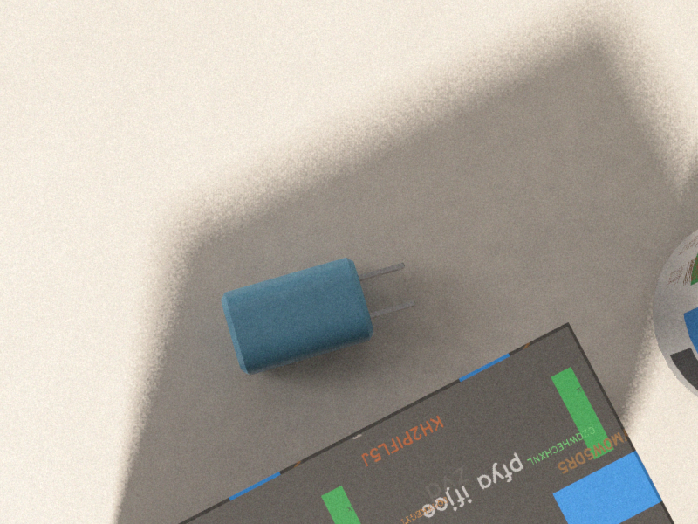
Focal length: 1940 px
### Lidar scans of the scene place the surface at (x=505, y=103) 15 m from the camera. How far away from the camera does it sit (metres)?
I think there's been a mix-up: it looks like 0.65 m, not 15 m.

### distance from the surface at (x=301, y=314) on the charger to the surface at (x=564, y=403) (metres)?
0.2 m.

